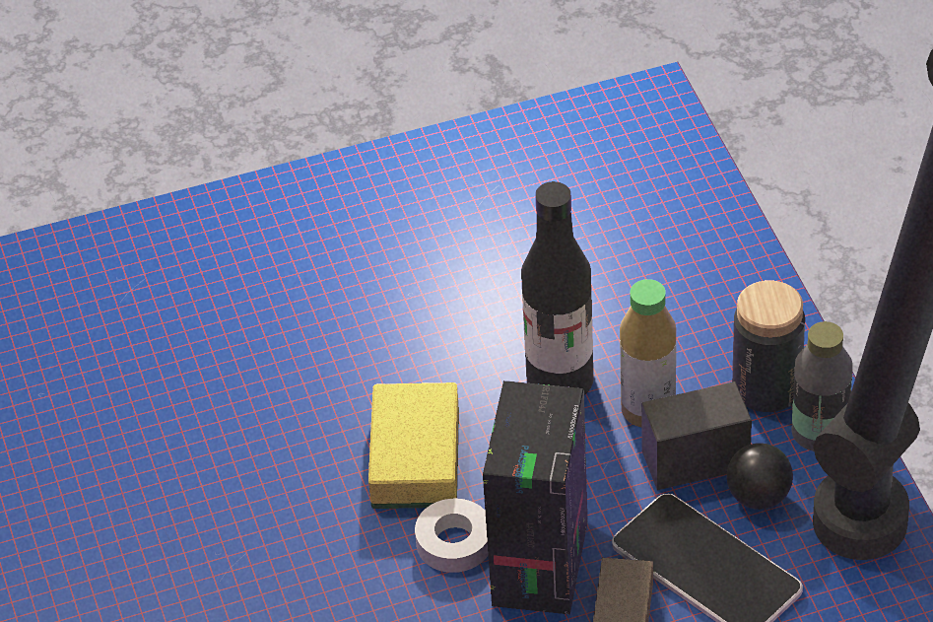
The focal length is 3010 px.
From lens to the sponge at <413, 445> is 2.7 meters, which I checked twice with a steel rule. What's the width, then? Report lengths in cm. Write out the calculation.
Distance from the camera = 270.0 cm (from the question)
Edges: (370, 445), (457, 445)
Size in pixels = 457 − 370 = 87 px
Real size = distance from the camera × size in pixels / focal length = 270.0 × 87 / 3010 = 7.8 cm
